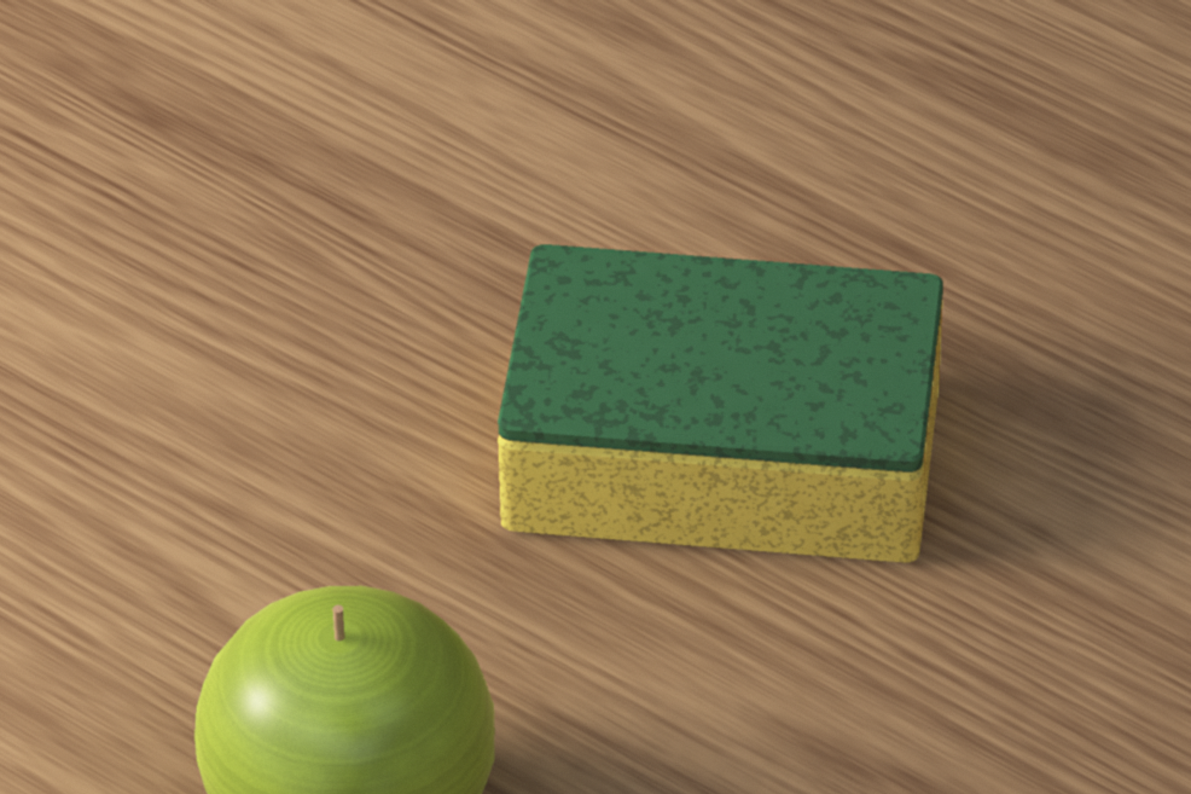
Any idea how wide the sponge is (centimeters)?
Around 8 cm
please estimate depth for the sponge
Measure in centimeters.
Around 150 cm
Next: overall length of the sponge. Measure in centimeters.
Around 11 cm
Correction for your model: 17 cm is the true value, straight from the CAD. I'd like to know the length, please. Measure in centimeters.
17 cm
